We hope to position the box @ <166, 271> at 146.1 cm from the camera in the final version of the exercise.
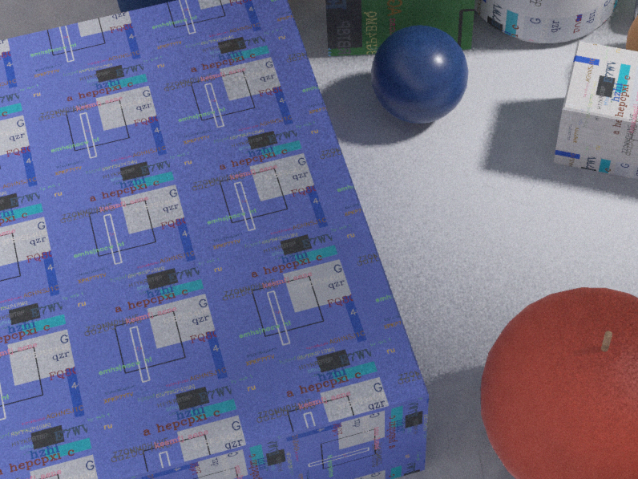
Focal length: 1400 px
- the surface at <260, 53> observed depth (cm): 57.6
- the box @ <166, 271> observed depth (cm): 52
